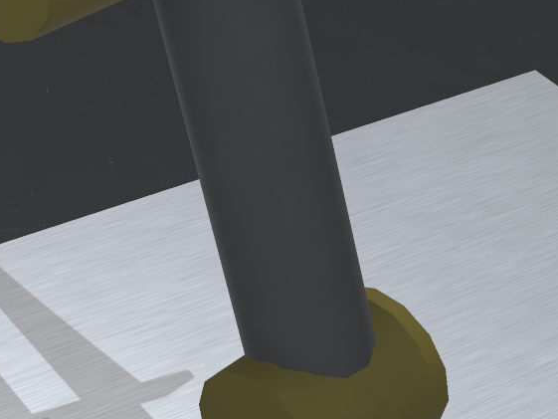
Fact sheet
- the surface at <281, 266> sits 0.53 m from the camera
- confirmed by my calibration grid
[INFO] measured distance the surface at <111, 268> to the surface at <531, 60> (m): 1.64
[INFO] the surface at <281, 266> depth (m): 0.53
